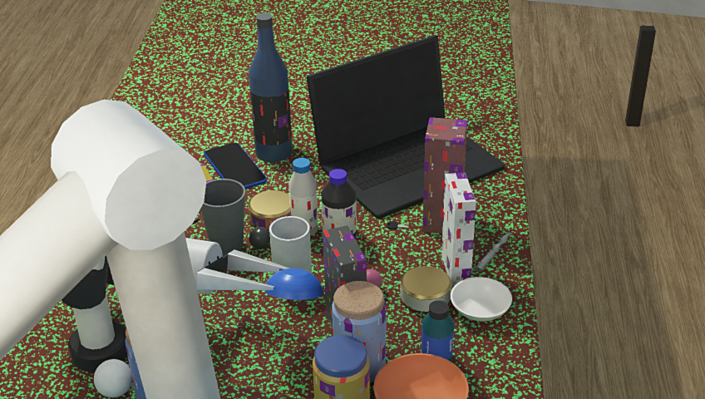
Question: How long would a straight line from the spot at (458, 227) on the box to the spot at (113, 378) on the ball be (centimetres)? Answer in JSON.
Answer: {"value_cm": 59}

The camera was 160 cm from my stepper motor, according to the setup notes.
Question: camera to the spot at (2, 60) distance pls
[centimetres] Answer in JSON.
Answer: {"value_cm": 381.6}

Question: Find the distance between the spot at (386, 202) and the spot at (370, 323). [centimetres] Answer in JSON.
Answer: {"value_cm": 47.3}

